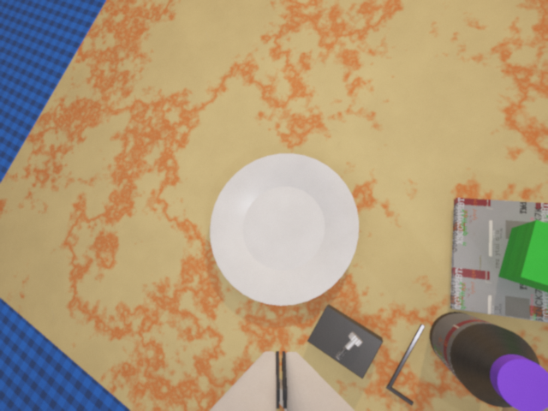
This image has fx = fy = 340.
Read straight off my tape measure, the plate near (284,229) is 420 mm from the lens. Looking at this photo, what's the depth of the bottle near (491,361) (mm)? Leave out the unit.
227
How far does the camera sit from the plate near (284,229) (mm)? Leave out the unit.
420
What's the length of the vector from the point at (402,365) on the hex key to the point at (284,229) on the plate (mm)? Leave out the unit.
197
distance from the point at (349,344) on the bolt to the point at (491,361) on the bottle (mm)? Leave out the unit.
142
